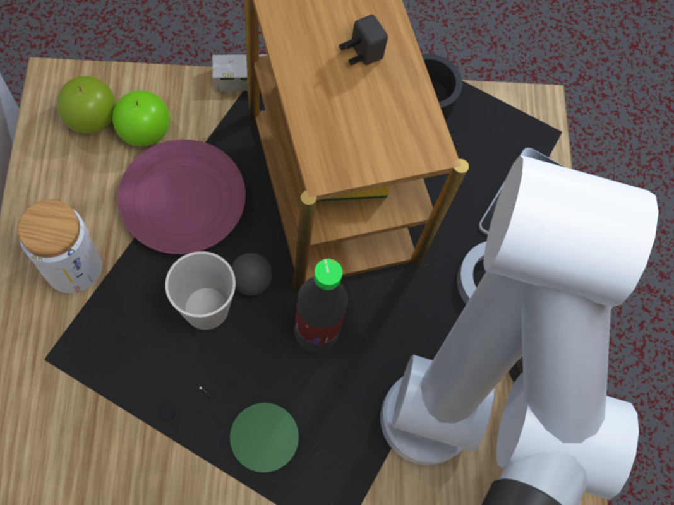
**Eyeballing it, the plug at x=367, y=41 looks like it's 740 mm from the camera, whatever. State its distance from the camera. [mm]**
866 mm.

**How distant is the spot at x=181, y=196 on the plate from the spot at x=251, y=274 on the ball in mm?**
Looks like 177 mm.

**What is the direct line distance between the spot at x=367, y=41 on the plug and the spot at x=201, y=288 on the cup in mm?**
Around 415 mm.

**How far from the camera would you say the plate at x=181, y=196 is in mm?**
It's about 1134 mm away.

